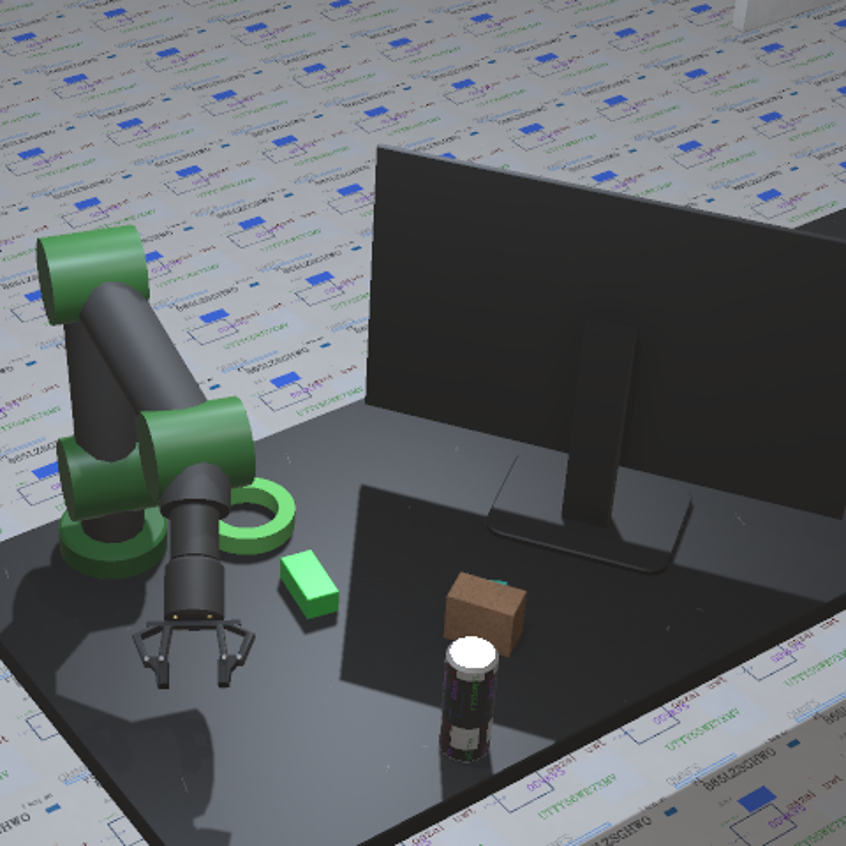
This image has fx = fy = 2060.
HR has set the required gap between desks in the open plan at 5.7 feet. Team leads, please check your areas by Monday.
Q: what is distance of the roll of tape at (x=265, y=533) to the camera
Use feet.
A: 7.8
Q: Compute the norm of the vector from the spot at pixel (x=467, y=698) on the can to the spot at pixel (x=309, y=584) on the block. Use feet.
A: 1
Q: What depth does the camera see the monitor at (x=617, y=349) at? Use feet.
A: 7.5
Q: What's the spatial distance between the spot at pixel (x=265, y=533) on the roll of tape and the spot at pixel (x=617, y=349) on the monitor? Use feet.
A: 1.5
